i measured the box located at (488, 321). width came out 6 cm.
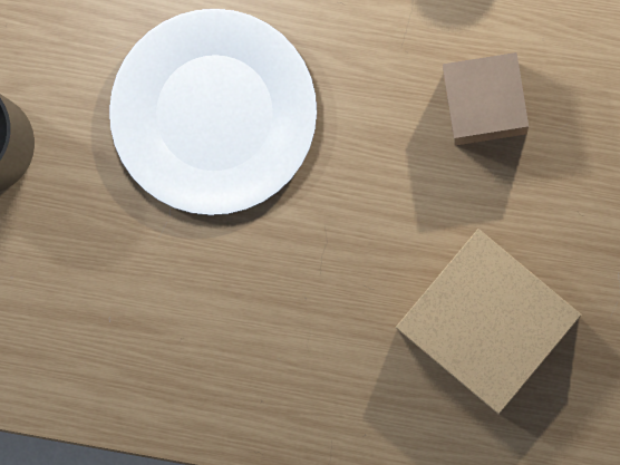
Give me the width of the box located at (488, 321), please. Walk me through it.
True size = 6.0 cm (as stated)
So the width is 6.0 cm.
